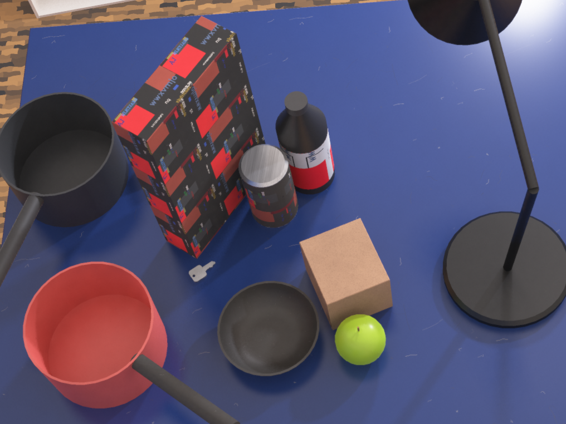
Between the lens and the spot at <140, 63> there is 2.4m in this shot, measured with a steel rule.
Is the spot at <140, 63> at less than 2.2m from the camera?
no

